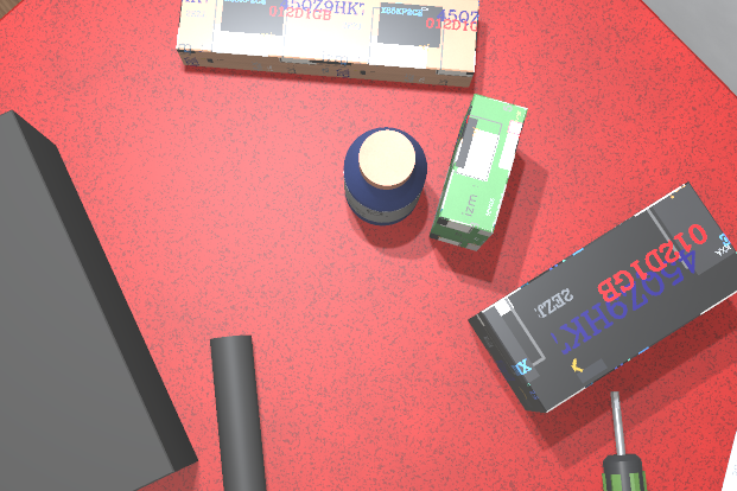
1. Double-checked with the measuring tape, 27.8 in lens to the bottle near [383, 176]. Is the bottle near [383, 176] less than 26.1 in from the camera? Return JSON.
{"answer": false}
